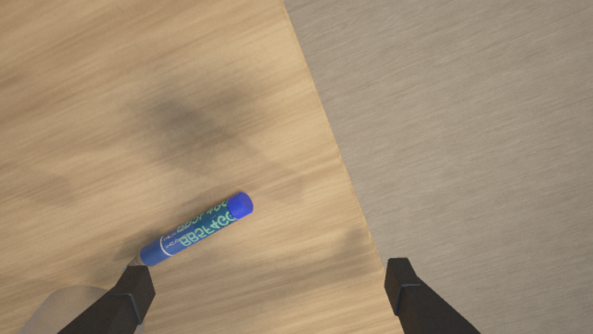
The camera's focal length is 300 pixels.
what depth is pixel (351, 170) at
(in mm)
Approximately 1140 mm

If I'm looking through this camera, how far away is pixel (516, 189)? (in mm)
Approximately 1196 mm

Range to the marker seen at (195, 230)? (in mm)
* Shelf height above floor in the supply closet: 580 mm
Approximately 169 mm

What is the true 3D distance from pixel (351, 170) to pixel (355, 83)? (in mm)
Approximately 320 mm

